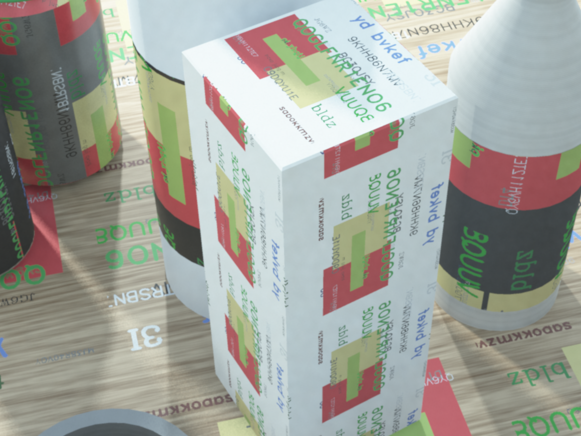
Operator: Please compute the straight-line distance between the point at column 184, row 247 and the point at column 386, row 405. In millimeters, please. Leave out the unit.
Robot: 123
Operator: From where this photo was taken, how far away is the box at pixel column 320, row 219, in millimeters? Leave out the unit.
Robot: 397
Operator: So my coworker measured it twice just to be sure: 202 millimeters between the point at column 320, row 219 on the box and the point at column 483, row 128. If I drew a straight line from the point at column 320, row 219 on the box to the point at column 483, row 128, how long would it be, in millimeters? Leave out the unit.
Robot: 202
